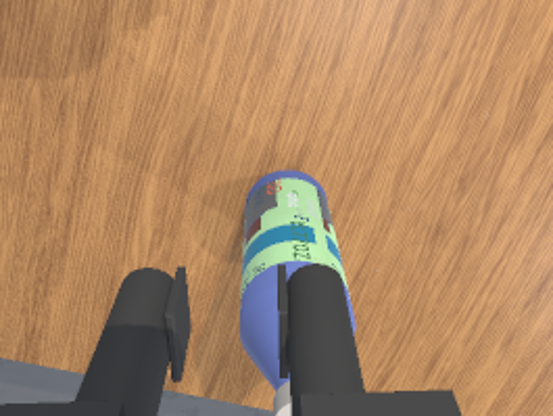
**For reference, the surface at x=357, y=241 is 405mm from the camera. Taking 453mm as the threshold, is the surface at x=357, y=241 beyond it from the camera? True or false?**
False

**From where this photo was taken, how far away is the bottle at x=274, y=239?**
About 304mm

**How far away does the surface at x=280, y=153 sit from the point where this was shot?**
About 371mm

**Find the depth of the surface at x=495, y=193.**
About 389mm

